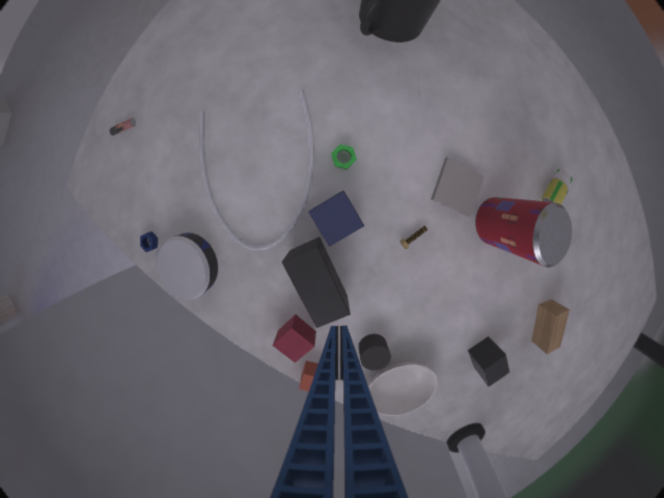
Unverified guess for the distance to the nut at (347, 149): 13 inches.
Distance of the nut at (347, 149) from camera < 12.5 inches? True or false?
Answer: True
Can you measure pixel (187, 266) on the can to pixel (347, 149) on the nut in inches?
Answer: 9.3
